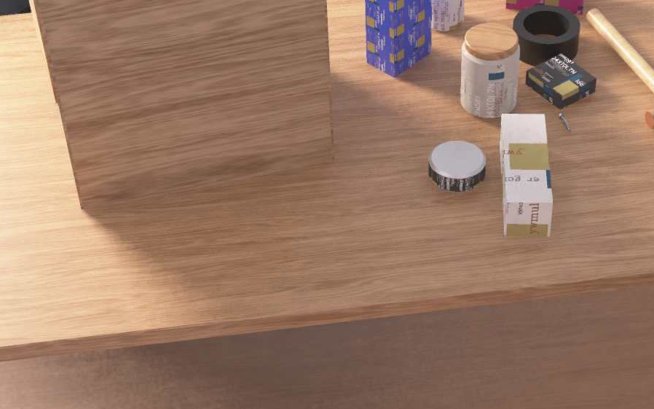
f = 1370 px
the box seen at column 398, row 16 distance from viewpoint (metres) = 2.16
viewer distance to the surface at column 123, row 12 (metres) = 1.82
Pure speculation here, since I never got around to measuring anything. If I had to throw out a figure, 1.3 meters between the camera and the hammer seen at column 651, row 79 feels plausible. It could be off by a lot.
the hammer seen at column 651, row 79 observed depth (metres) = 2.17
